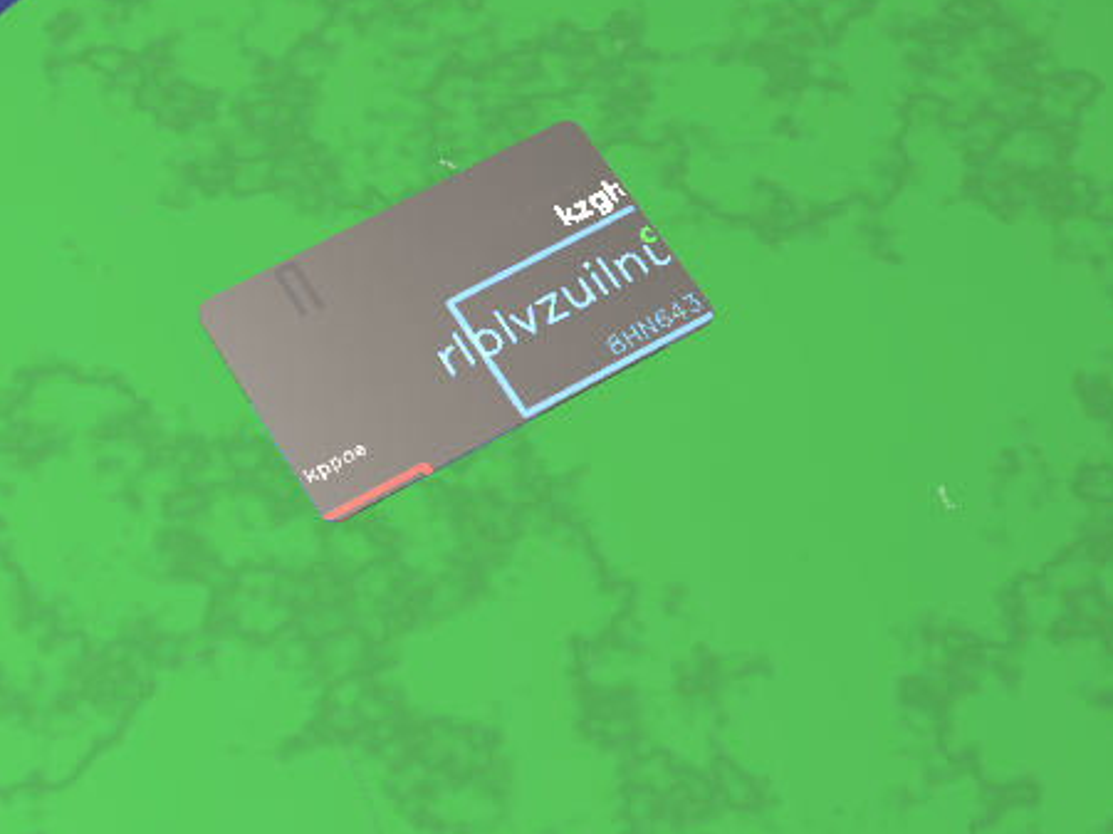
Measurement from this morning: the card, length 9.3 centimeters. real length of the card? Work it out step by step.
Actual size = 9.3 cm (from the question)
No estimate is needed, so the answer is 9.3 cm.
